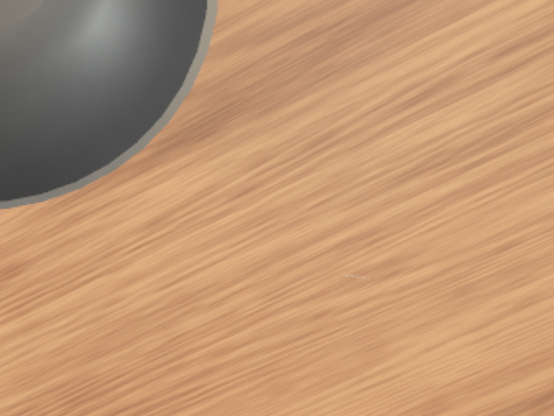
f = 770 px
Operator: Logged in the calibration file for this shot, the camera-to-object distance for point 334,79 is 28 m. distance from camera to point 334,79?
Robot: I think there's been a mix-up: it looks like 28.5 centimeters, not 28 m.
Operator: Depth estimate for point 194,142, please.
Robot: 28.7 centimeters
